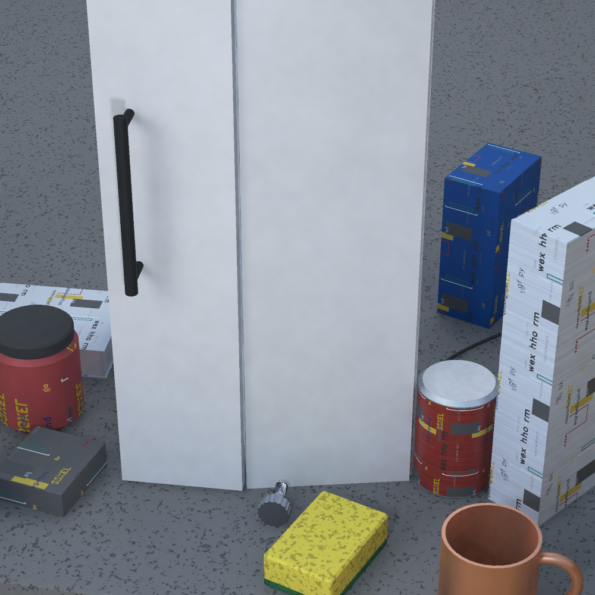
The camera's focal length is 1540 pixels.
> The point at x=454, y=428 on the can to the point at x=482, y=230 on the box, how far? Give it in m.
0.309
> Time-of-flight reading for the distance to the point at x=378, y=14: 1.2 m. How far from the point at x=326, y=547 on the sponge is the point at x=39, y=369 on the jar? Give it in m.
0.342
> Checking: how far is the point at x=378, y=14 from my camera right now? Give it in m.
1.2
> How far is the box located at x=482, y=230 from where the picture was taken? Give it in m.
1.615
